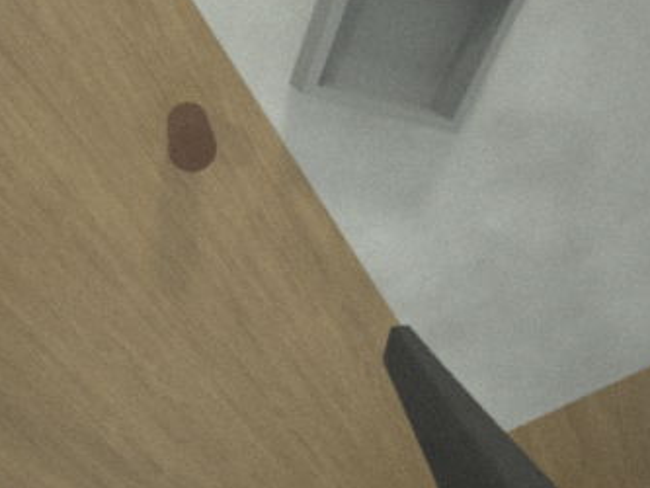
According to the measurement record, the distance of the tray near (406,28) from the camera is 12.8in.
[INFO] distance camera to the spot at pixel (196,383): 16.1in
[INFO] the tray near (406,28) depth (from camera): 12.8in
